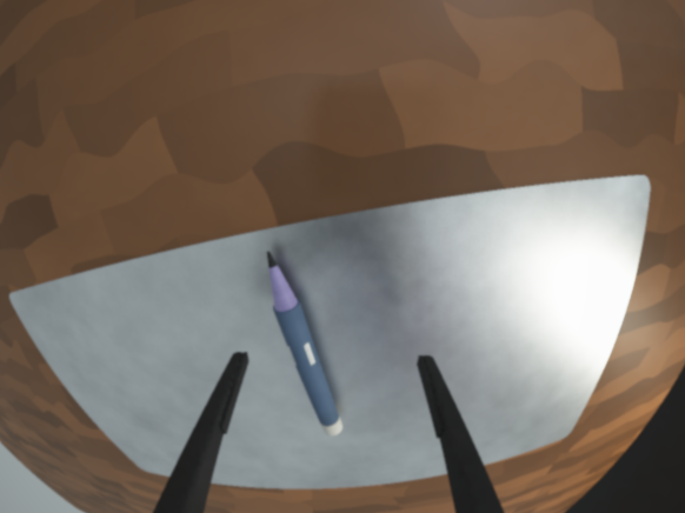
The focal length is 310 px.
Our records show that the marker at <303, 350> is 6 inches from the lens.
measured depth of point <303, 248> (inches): 6
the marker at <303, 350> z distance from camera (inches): 6
